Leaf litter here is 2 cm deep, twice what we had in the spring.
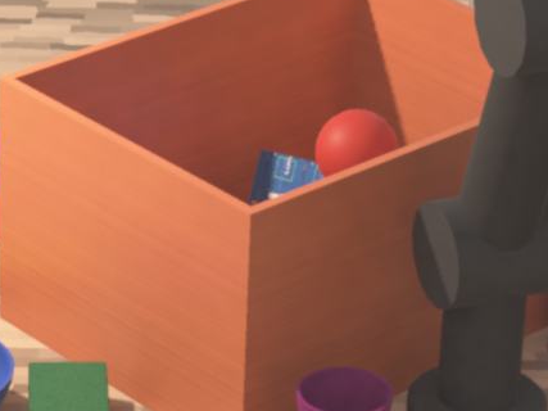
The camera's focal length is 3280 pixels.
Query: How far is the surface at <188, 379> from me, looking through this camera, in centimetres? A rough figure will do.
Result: 255
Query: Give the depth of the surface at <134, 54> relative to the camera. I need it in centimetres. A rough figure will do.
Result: 271
